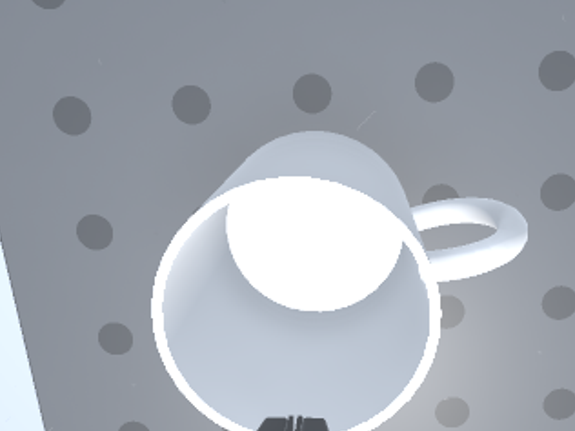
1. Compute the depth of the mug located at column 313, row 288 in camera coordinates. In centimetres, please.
It's roughly 31.6 centimeters from the lens.
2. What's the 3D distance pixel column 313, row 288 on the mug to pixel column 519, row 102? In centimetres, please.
They're about 12 centimeters apart.
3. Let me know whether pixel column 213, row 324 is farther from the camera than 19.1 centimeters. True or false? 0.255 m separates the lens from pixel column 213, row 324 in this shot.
True.
